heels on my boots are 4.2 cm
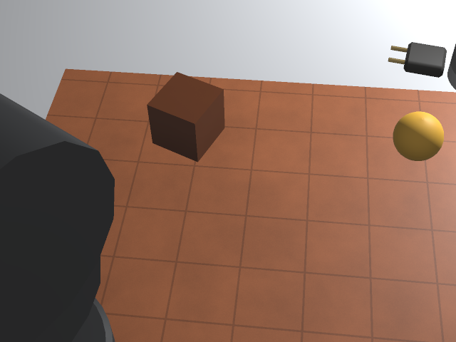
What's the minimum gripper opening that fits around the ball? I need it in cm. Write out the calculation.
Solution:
Distance from the camera ≈ 59.0 cm
Opposite edges: (392, 136), (443, 136)
Span in pixels = 443 - 392 = 51 px
Focal length ≈ 690 px
Real span = distance from the camera · span in pixels / focal length = 59.0 · 51 / 690 = 4.4 cm
